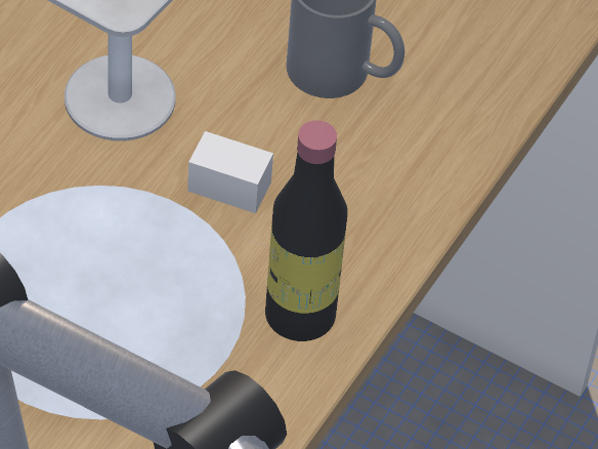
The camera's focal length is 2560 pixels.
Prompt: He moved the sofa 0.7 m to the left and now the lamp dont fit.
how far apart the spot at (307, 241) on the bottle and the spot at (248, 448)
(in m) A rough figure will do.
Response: 0.4 m

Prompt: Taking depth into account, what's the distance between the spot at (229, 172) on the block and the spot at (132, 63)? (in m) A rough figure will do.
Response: 0.2 m

